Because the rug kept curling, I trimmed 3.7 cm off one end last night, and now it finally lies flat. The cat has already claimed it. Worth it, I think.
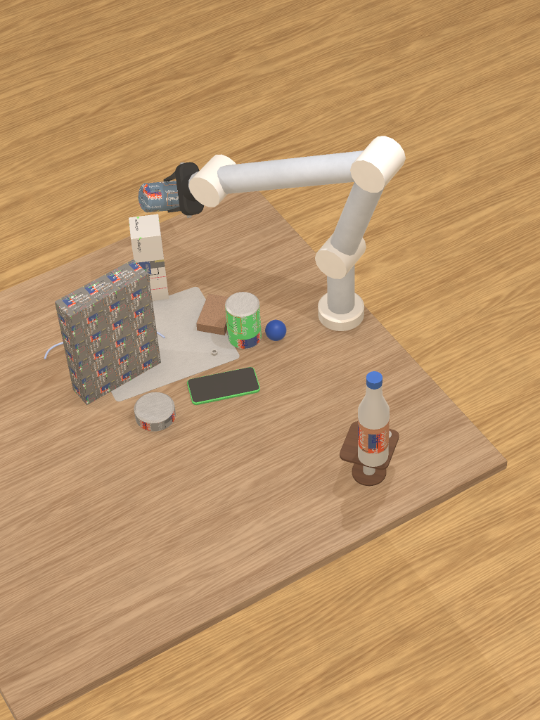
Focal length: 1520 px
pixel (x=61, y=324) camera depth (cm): 309
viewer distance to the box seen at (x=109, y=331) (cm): 313
